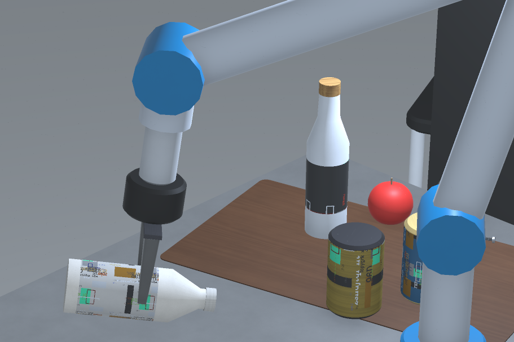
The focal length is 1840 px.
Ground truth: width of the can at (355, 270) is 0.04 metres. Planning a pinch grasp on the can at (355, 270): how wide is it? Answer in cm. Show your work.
Physical size ≈ 4.0 cm (from the question)
So the width is 4.0 cm.
